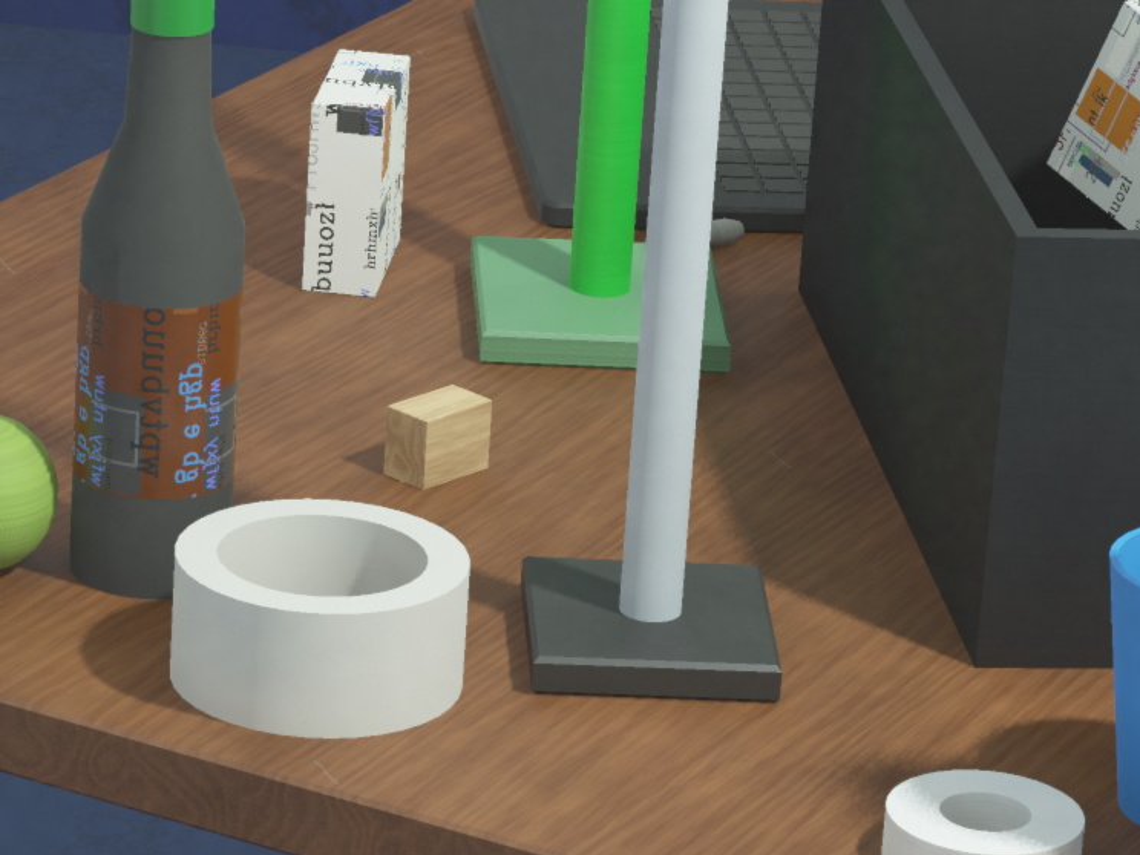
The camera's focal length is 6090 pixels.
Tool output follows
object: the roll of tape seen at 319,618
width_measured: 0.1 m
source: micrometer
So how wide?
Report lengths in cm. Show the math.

True span ≈ 10.0 cm, as given
So the width is 10.0 cm.
